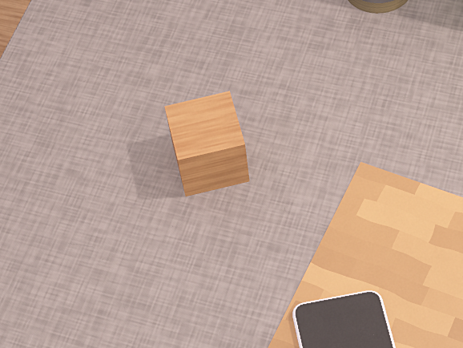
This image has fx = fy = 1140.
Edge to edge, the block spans 6 cm.
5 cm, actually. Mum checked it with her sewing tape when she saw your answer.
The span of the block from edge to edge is 5 cm.
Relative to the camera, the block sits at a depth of 83 cm.
